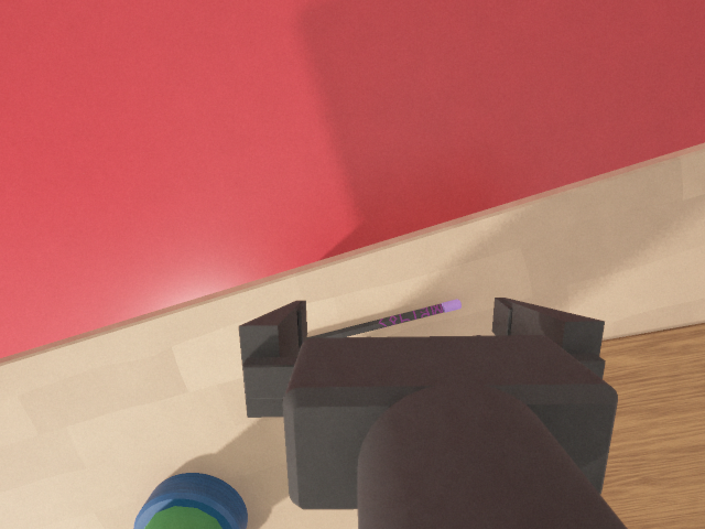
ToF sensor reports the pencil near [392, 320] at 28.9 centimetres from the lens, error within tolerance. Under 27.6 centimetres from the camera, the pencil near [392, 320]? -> No
